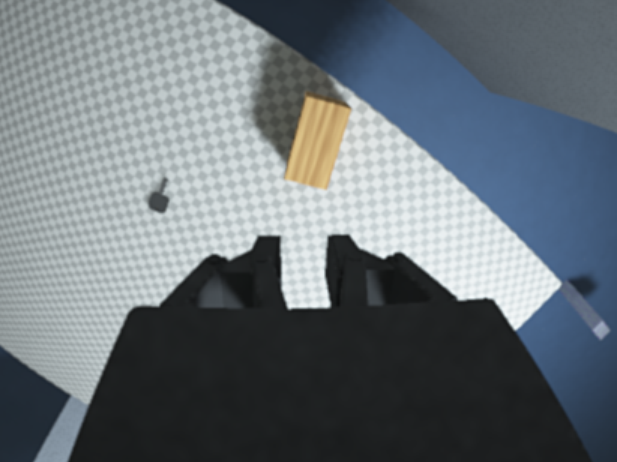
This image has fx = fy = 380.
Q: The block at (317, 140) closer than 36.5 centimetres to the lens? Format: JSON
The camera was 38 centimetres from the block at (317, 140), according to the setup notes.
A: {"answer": false}
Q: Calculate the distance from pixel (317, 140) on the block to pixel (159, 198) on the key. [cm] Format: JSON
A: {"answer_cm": 22.6}
